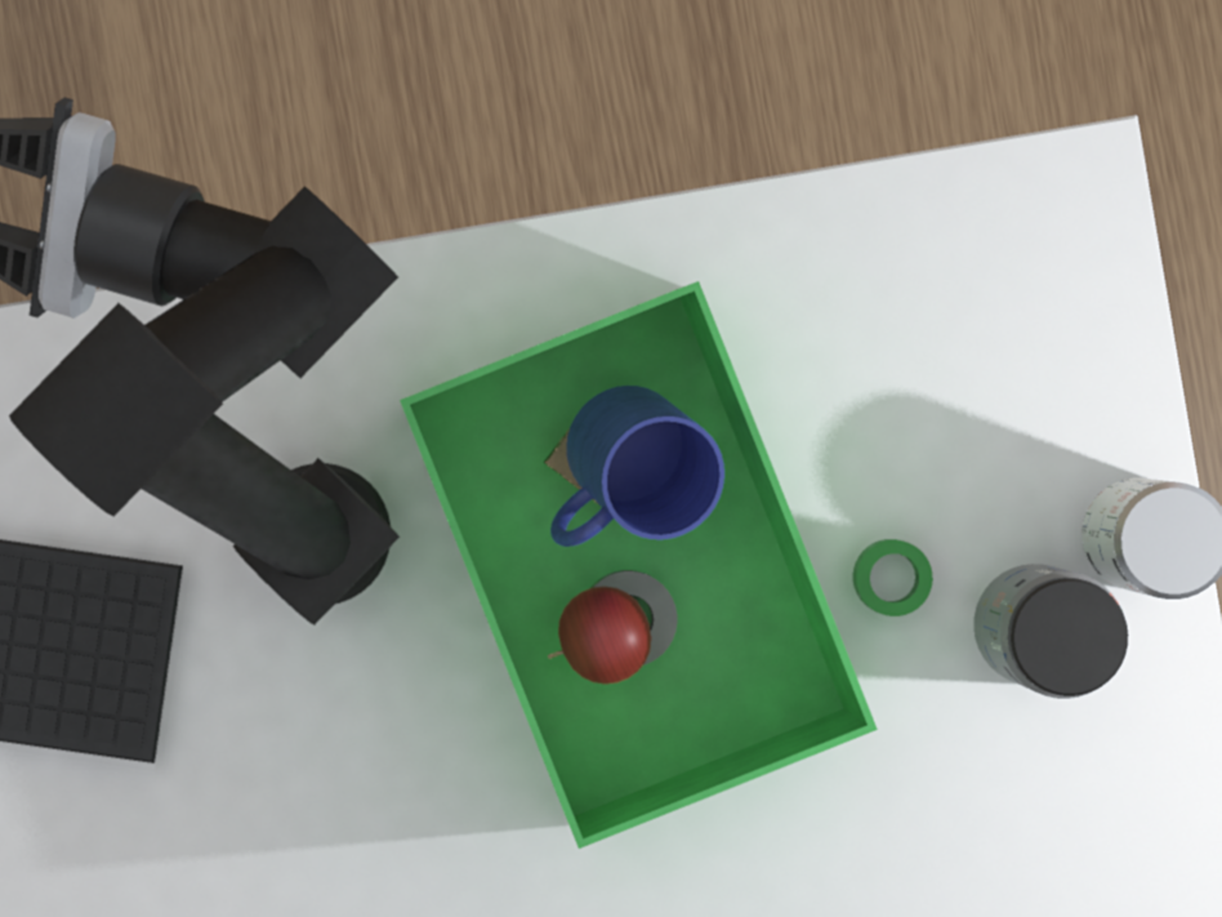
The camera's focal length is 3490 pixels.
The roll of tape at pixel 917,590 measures 0.05 m across.
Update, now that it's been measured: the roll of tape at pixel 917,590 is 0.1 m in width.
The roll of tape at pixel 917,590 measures 0.1 m across.
